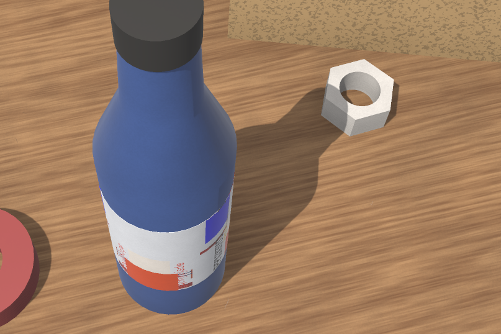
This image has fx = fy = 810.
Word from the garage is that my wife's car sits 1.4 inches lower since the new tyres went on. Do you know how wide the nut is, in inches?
Just about 1.6 inches.
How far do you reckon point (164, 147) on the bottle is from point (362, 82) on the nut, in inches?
They're about 9.3 inches apart.
